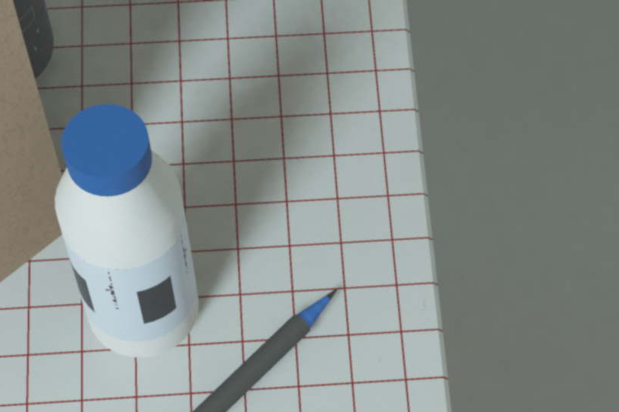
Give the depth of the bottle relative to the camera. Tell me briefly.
Approximately 591 mm.
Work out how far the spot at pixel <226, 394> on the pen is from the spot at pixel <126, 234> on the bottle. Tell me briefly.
Estimated: 95 mm.
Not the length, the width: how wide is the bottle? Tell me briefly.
Around 44 mm, I'd say.
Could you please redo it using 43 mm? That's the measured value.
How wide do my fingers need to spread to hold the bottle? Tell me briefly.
From what you told me, 43 mm.
